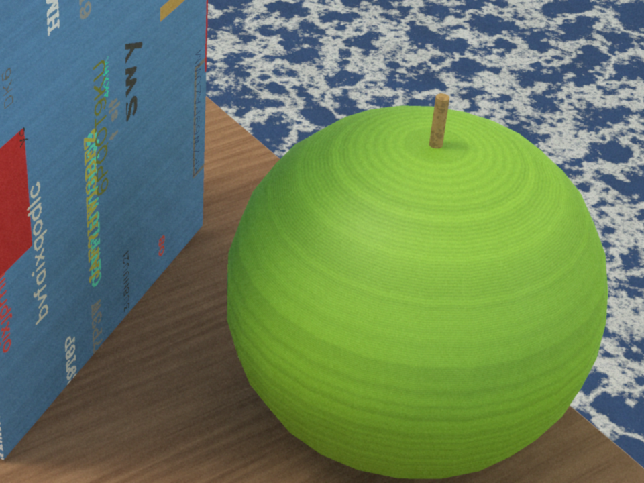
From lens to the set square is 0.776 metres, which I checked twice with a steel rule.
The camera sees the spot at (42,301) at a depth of 0.269 metres.
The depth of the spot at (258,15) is 2.313 metres.
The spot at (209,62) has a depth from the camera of 2.179 metres.
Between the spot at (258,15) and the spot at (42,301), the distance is 2.082 metres.
